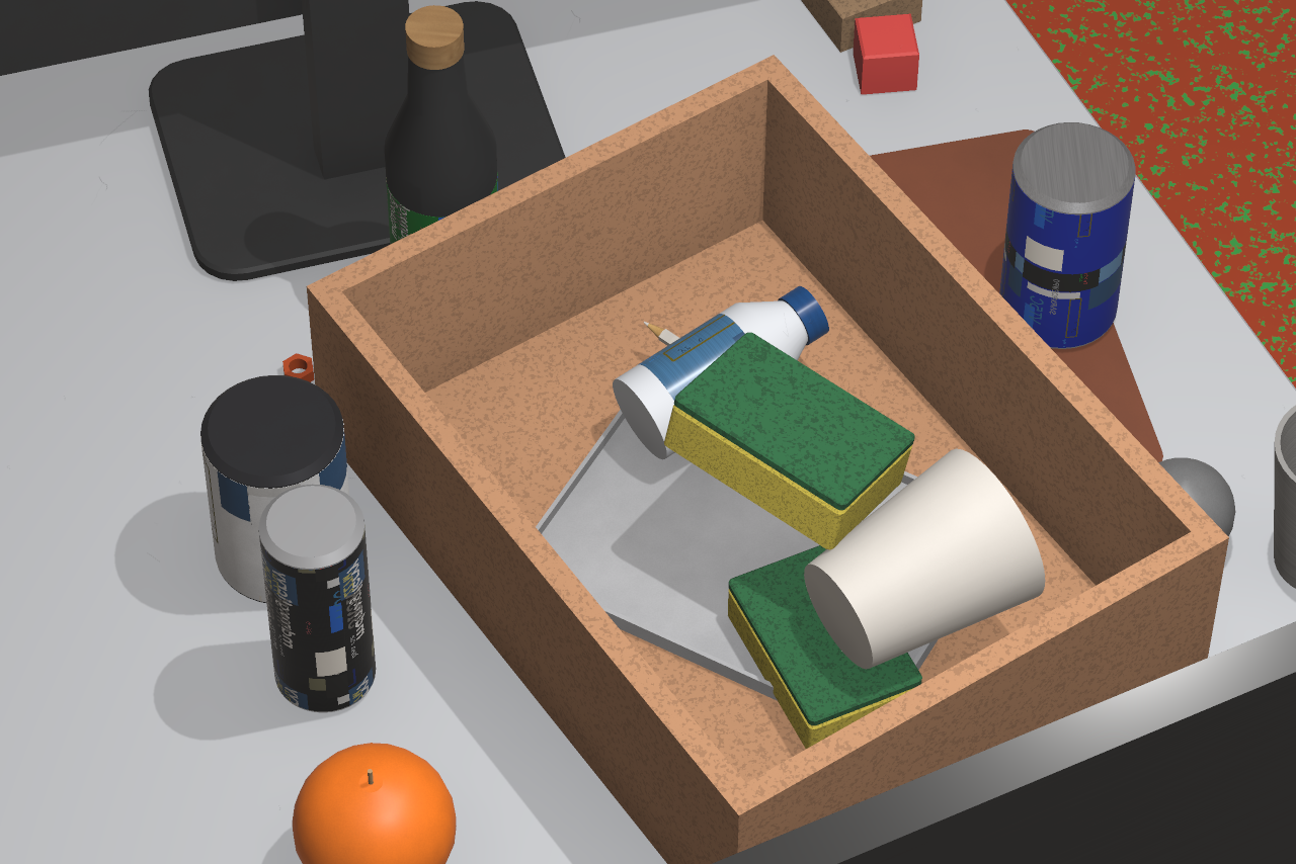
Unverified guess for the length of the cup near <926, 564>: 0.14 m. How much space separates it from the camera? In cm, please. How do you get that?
Actual size ≈ 11.8 cm
Opposite edges: (829, 633), (1017, 508)
Apparent size = sqrt((1017 - 829)^2 + (633 - 508)^2) = 226 px
Focal length ≈ 4420 px
Depth = focal length * actual size / apparent size = 4420 * 11.8 / 226 = 230.8 cm
